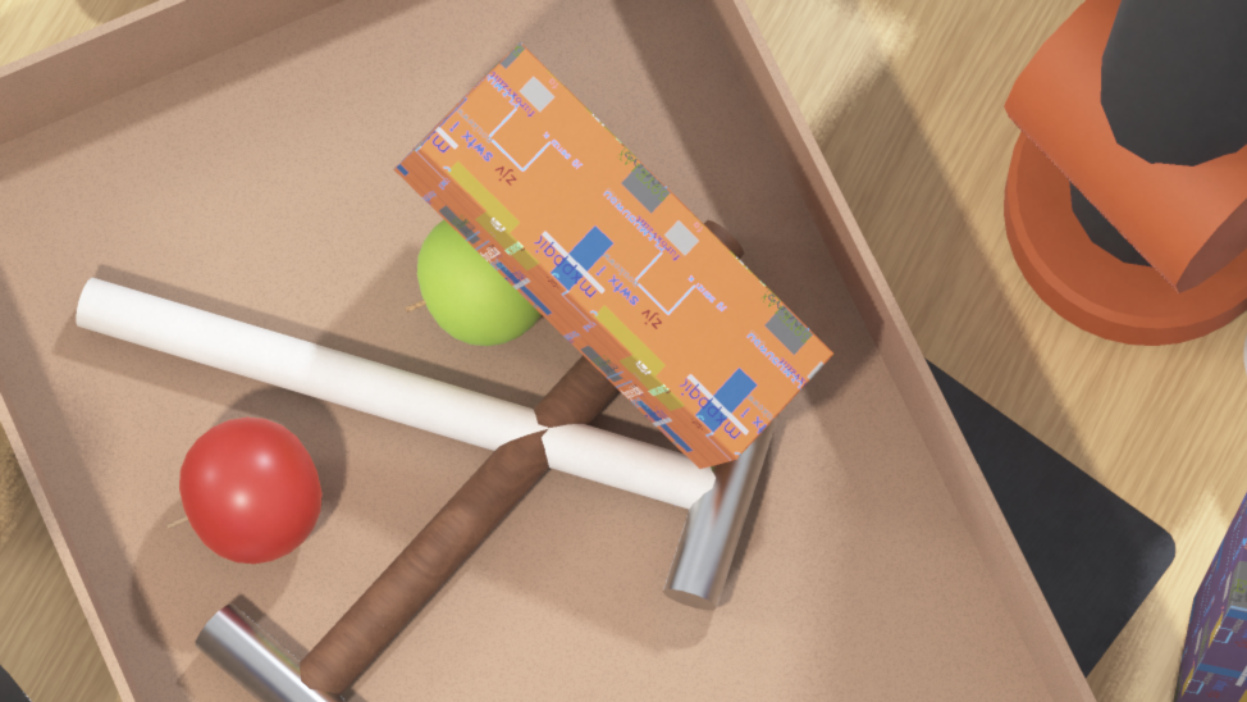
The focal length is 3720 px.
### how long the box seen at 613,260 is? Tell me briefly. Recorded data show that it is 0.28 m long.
Based on your figure, 0.28 m.

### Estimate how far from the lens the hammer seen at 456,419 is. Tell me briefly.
2.45 m.

